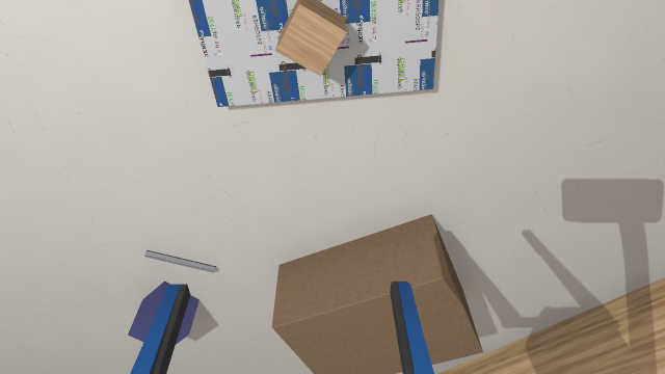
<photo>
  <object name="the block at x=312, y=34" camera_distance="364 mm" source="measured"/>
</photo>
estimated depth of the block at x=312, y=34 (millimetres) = 364
